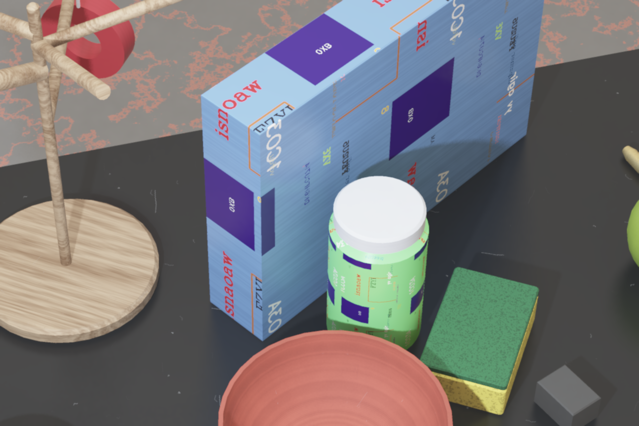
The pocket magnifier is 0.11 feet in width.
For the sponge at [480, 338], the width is 0.2 feet.
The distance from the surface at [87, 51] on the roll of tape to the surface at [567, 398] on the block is 1.5 feet.
